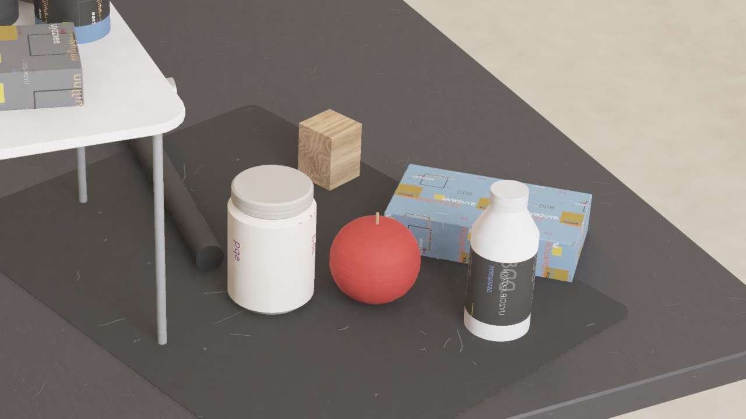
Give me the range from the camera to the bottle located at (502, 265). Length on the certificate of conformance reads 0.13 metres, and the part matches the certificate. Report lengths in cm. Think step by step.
Physical span ≈ 13.0 cm (from the question)
Endpoints: (494, 340), (510, 179)
Span in the image = √((510 − 494)² + (340 − 179)²) = 162 px
Focal length ≈ 1700 px
Depth = focal length × physical span / span in the image = 1700 × 13.0 / 162 = 136.4 cm
